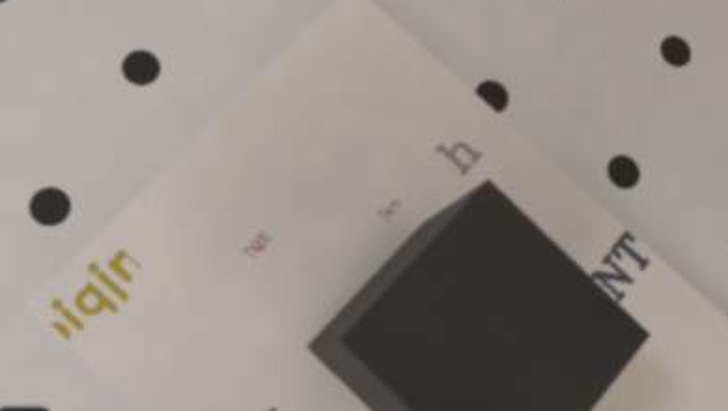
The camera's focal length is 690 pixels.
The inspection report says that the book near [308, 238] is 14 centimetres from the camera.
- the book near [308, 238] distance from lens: 14 centimetres.
